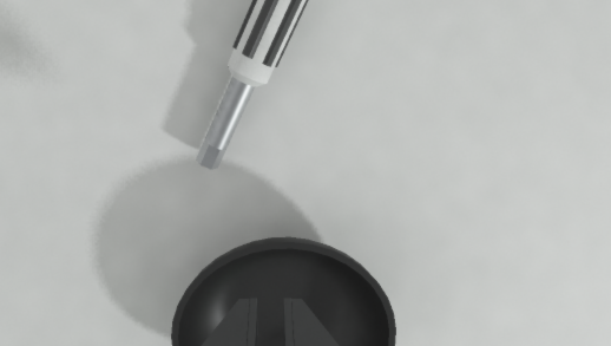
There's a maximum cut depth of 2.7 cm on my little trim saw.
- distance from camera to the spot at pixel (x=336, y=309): 23.9 cm.
